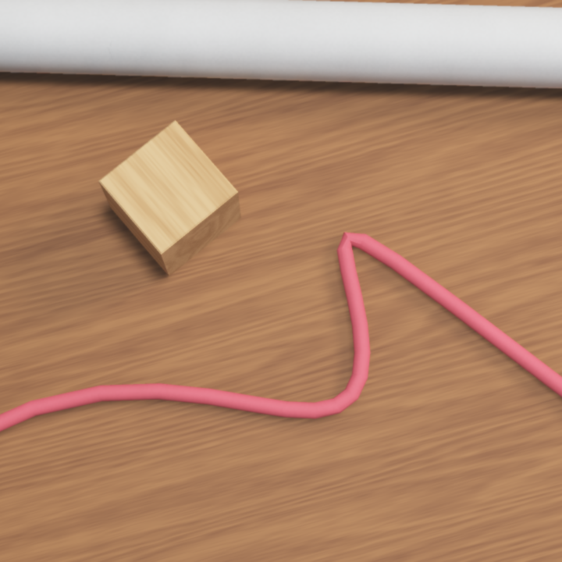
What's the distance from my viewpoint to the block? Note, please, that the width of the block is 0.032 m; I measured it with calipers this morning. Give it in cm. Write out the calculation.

Physical span = 3.2 cm (your figure)
Edges: (131, 230), (213, 164)
Apparent span = √((213 − 131)² + (230 − 164)²) = 105 px
Focal length ≈ 1350 px
Distance from the camera = focal length × physical span ÷ apparent span = 1350 × 3.2 ÷ 105 = 41.1 cm
